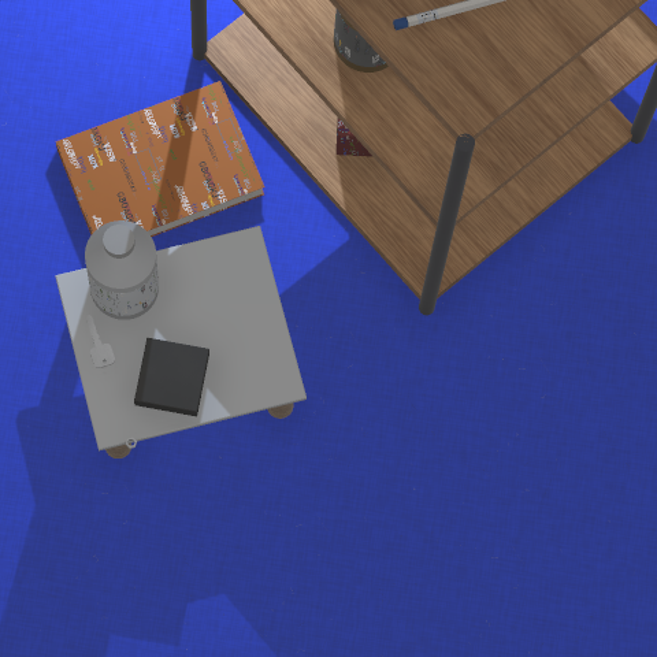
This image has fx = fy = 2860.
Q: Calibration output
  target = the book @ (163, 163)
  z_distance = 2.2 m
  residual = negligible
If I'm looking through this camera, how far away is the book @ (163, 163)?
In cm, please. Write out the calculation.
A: Depth ≈ 220.0 cm (given)
Answer: 220.0 cm
